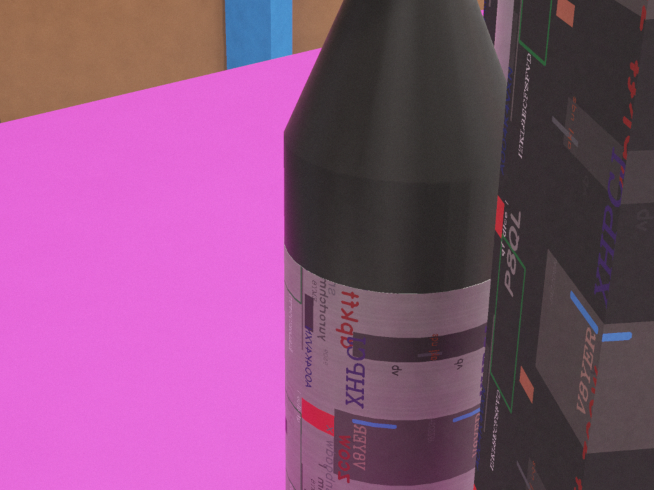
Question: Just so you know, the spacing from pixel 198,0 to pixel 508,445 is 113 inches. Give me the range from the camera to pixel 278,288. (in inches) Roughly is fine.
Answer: 28 inches

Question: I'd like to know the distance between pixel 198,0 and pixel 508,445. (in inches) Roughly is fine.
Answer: 113 inches

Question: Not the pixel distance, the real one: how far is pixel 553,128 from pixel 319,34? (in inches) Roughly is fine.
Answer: 114 inches

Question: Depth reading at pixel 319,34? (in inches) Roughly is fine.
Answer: 120 inches

